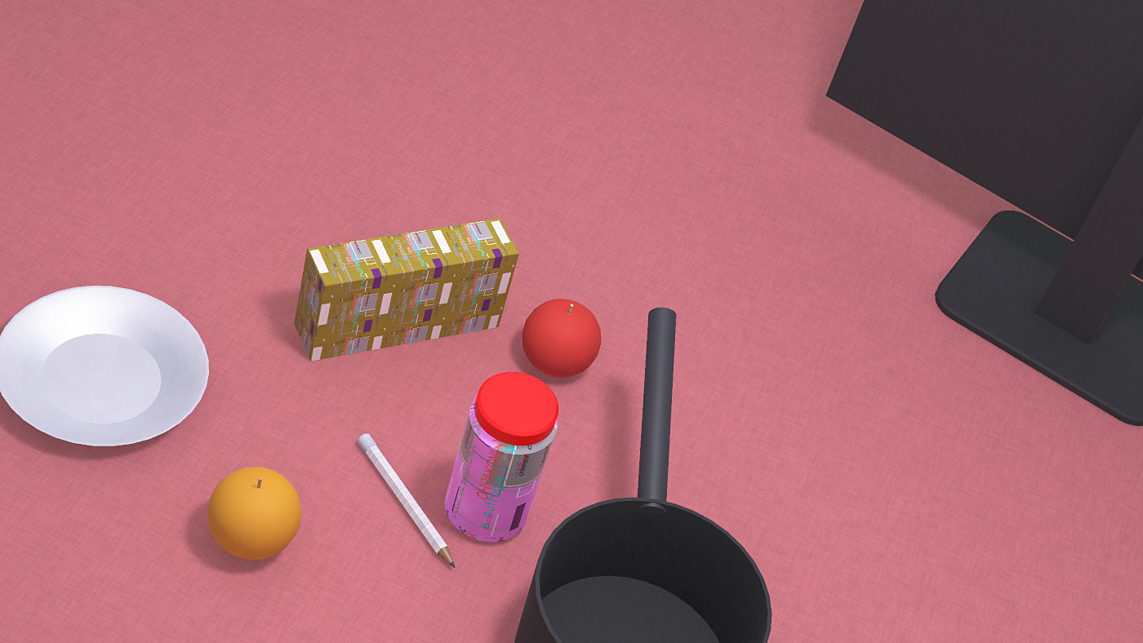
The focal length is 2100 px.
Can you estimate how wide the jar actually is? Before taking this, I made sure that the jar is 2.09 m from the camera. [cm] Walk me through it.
Distance from the camera = 209.0 cm (as stated)
Edges: (461, 443), (543, 470)
Span in the image = √((543 − 461)² + (470 − 443)²) = 86 px
True span = distance from the camera × span in the image / focal length = 209.0 × 86 / 2100 = 8.6 cm
